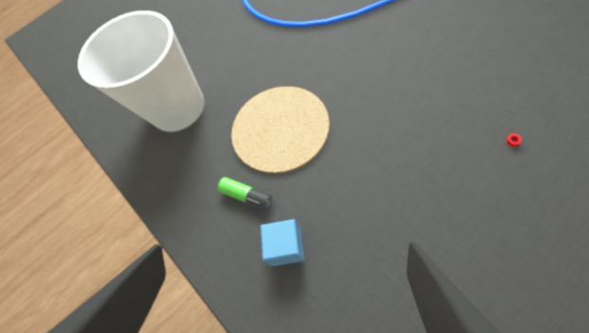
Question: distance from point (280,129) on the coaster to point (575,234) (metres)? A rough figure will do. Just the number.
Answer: 0.26

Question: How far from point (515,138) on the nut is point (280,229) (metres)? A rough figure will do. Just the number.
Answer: 0.22

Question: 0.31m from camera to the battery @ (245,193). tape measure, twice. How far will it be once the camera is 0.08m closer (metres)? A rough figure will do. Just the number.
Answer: 0.23

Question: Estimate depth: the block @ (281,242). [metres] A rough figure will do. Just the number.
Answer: 0.27

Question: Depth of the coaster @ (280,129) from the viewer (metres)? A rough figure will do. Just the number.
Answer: 0.34

